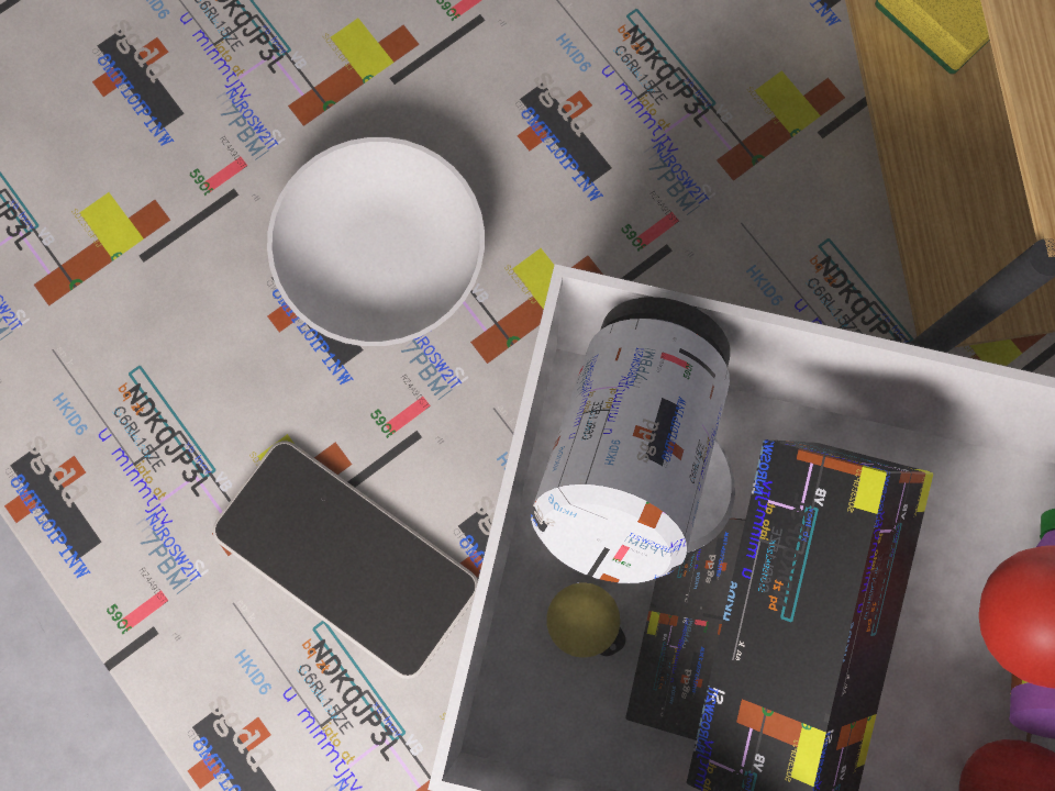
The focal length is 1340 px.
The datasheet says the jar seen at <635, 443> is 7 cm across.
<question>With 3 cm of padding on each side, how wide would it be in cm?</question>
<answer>13 cm</answer>
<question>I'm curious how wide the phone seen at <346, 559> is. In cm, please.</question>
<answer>7.3 cm</answer>
